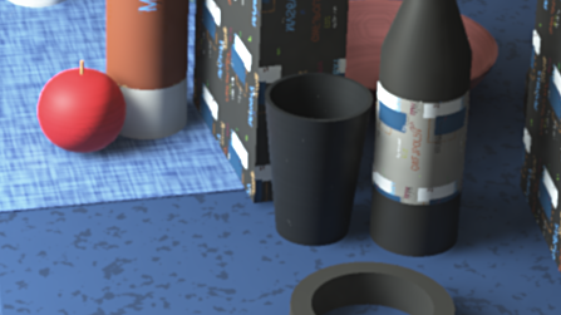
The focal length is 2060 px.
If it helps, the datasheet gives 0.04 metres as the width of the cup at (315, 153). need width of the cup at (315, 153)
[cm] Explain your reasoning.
Physical span ≈ 4.0 cm, as given
So the width is 4.0 cm.
